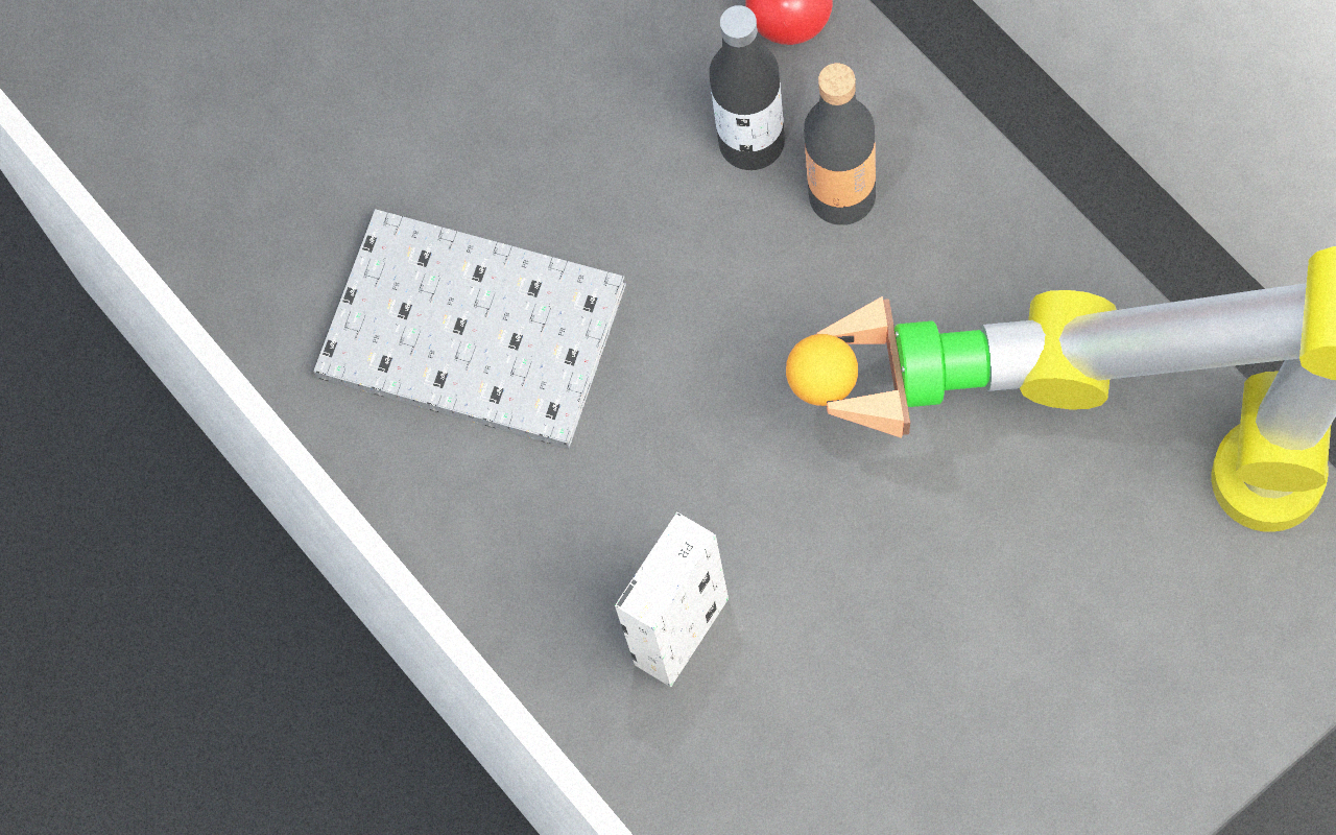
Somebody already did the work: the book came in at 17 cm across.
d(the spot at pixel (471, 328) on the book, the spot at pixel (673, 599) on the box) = 40 cm
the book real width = 17 cm
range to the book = 264 cm
